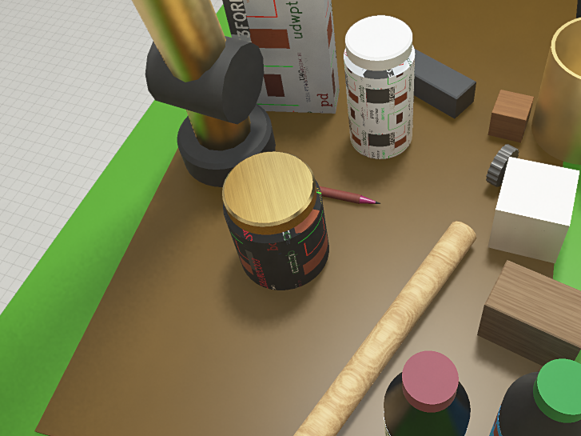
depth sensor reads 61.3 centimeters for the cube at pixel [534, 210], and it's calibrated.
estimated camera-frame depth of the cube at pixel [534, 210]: 61.3 centimeters.
